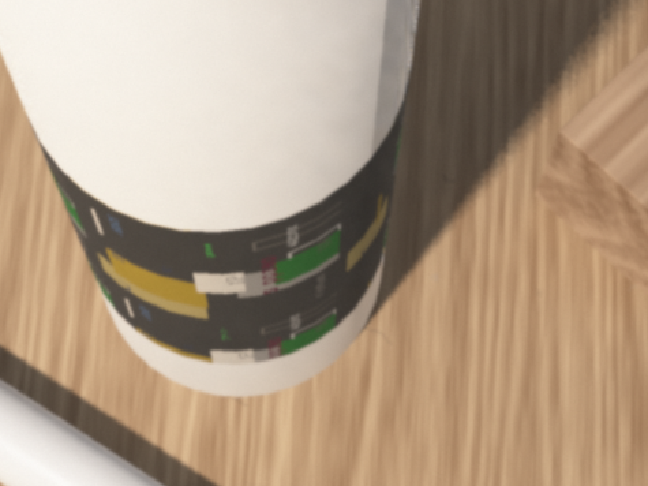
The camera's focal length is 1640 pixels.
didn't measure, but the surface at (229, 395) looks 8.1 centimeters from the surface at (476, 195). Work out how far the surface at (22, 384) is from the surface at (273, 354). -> ~9 centimeters.
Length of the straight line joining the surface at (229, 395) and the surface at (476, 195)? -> ~10 centimeters.
